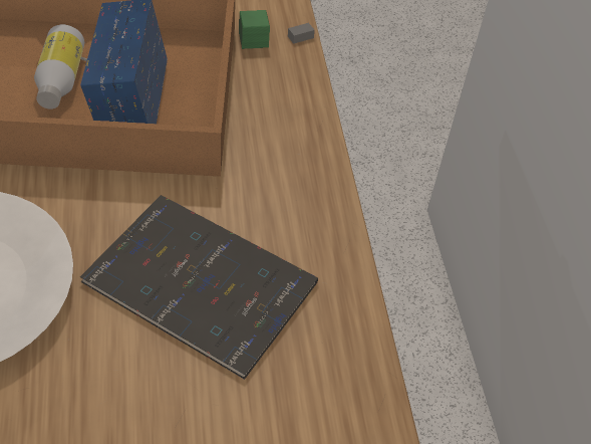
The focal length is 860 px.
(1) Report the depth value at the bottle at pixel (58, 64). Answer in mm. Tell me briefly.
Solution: Around 1107 mm.
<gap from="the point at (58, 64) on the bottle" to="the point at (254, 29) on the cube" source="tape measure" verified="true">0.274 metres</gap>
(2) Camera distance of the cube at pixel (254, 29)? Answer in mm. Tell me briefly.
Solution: Depth: 1180 mm.
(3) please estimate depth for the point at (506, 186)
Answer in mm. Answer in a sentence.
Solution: That's 1432 mm.
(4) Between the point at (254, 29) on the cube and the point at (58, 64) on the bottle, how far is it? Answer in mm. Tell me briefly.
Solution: Straight line: 274 mm.
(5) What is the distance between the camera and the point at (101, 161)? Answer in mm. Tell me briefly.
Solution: 1023 mm from the camera.
